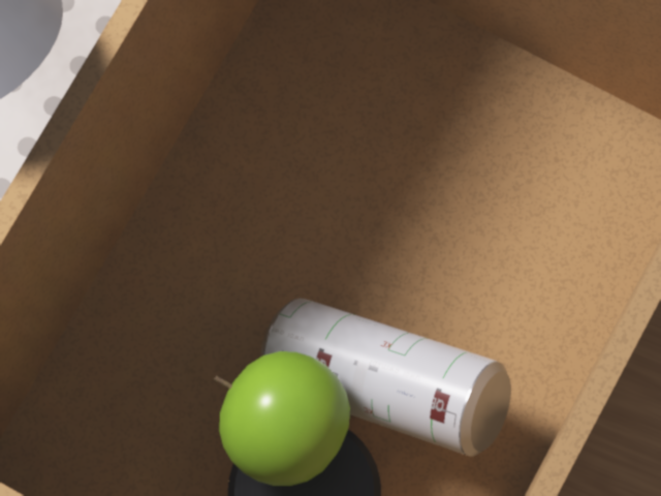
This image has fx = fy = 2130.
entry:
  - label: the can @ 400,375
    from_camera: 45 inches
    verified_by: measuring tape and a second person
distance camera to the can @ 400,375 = 45 inches
